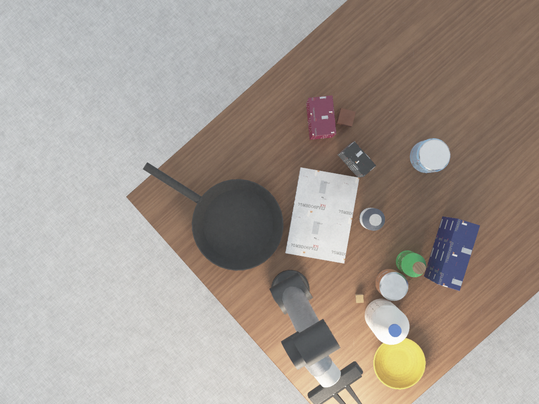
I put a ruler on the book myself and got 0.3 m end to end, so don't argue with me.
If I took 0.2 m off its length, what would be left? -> 0.1 m
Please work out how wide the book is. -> 0.21 m
